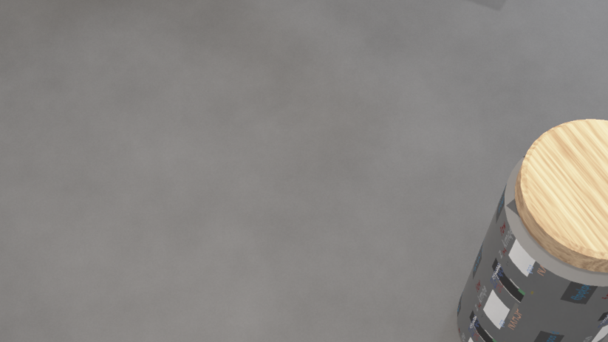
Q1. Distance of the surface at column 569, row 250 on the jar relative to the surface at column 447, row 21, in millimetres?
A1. Approximately 272 millimeters

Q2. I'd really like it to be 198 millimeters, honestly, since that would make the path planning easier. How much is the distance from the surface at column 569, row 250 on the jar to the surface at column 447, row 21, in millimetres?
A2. Approximately 272 millimeters

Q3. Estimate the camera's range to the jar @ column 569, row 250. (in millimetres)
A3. Approximately 398 millimeters

